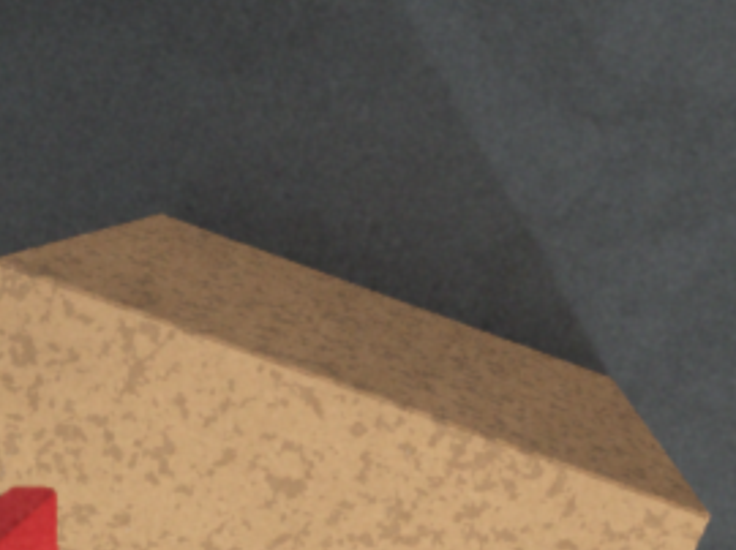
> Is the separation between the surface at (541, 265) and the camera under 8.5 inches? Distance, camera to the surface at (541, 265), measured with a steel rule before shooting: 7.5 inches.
Yes
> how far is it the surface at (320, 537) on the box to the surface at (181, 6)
Around 5 inches
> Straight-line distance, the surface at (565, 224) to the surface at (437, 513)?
Around 3.5 inches
